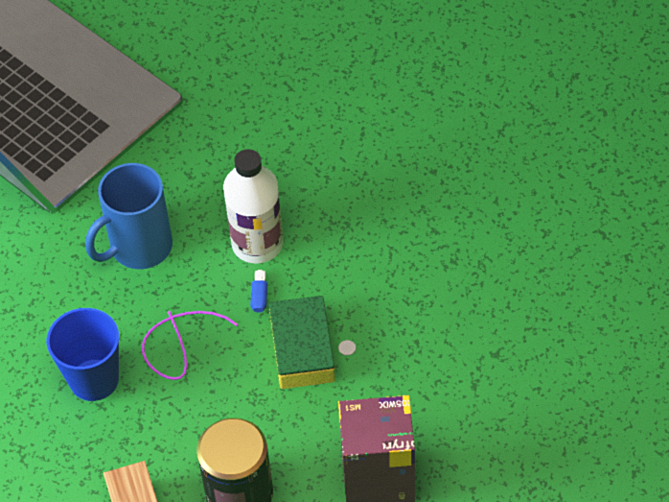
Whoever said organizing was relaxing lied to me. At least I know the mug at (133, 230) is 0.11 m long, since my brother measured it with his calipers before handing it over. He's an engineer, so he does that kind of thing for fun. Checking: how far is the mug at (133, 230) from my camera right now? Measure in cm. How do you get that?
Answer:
True size ≈ 11.0 cm (given)
Opposite edges: (124, 265), (144, 165)
Apparent size = sqrt((144 - 124)^2 + (265 - 165)^2) = 102 px
Focal length ≈ 1940 px
Depth = focal length * true size / apparent size = 1940 * 11.0 / 102 = 209.2 cm
